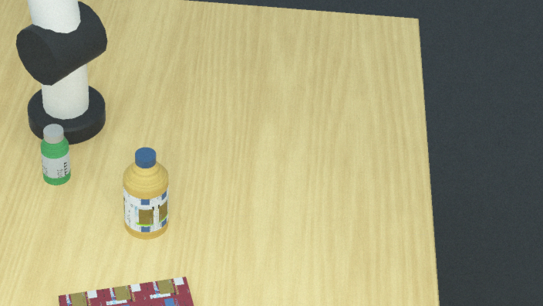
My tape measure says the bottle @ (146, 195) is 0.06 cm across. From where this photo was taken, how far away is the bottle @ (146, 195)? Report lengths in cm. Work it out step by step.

0.06 cm can't be right, so I'll go by the picture.
Actual size ≈ 6.3 cm
Opposite edges: (123, 193), (168, 193)
Size in the image = 168 − 123 = 45 px
Focal length ≈ 1100 px
Distance from the camera = focal length × actual size / size in the image = 1100 × 6.3 / 45 = 154.0 cm
